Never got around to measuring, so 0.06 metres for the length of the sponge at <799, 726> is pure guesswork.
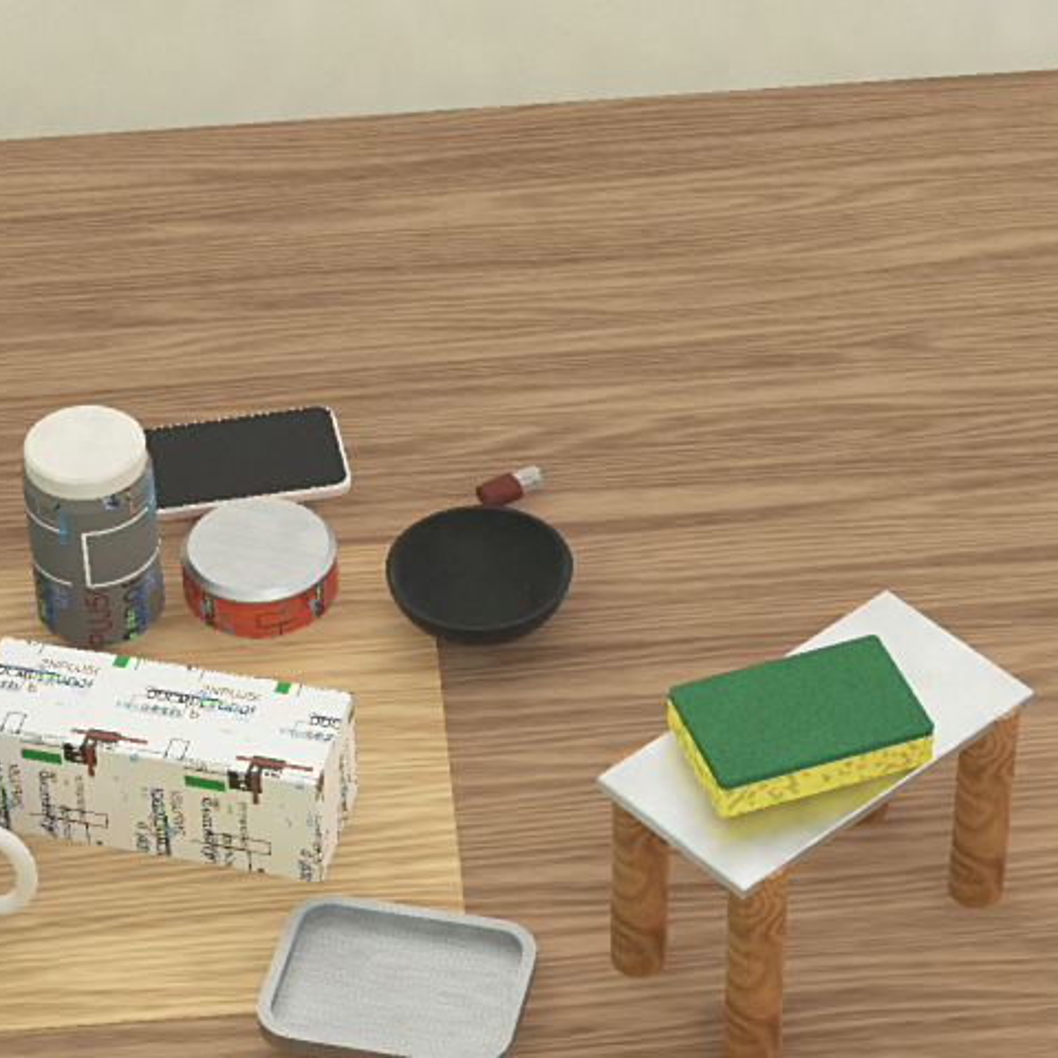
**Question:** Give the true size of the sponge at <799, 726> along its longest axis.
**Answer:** Approximately 0.11 metres

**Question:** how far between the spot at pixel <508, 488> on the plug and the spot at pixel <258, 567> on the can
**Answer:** Approximately 0.16 metres

